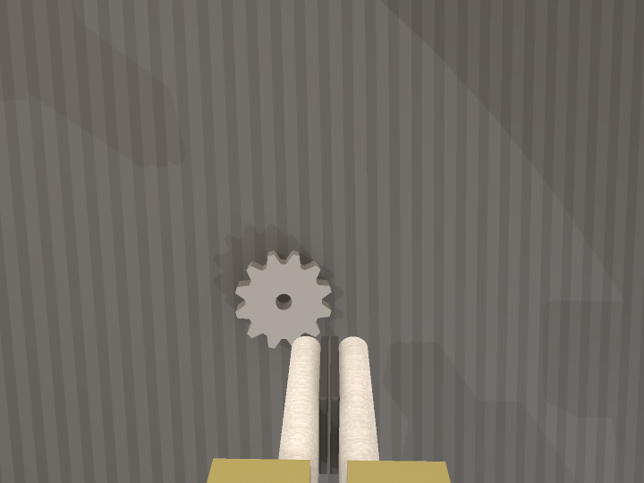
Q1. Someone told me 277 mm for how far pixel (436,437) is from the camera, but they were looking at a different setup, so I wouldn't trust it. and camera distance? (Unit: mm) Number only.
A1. 239

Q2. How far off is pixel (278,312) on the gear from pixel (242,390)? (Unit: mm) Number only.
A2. 42

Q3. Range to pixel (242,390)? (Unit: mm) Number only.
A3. 229

